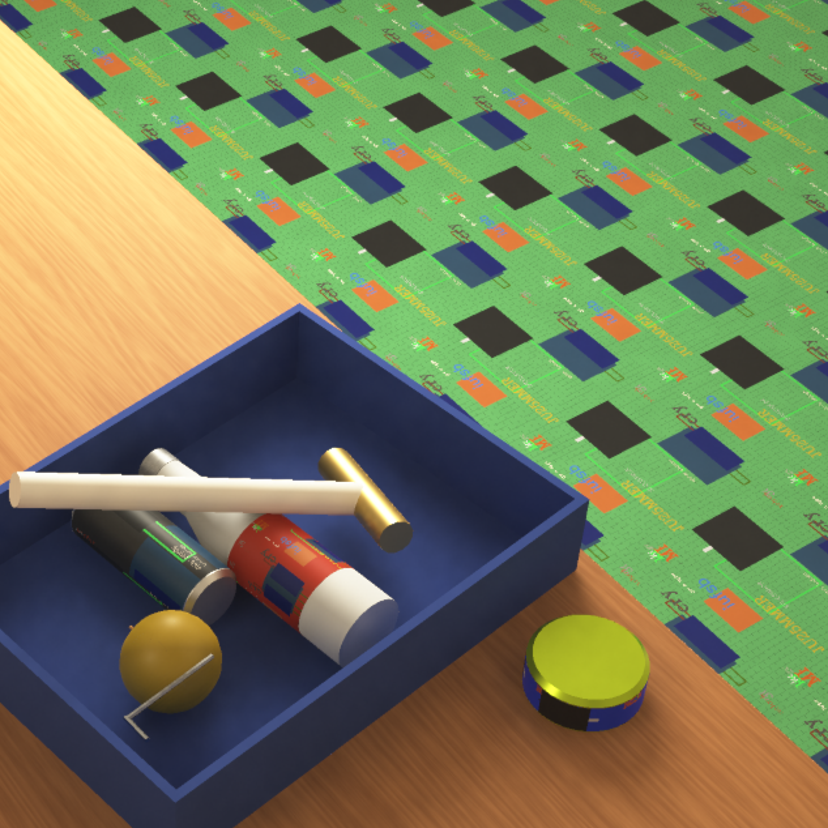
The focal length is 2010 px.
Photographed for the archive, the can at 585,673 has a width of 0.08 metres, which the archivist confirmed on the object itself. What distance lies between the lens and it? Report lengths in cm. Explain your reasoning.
Real span ~ 8.0 cm, as given
Endpoints: (525, 658), (646, 688)
Span in pixels = sqrt((646 - 525)**2 + (688 - 658)**2) = 125 px
Depth = focal length * real span / span in pixels = 2010 * 8.0 / 125 = 128.6 cm
